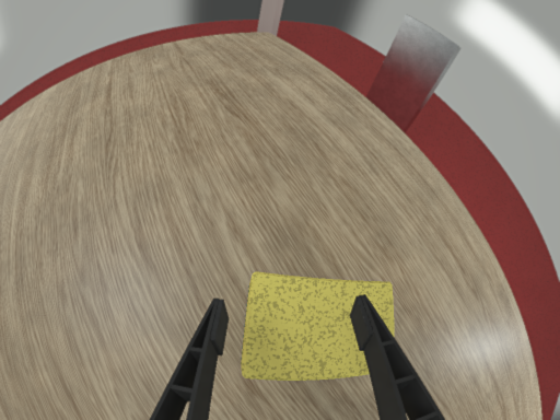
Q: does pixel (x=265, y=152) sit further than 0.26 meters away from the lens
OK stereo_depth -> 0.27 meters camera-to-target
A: Yes
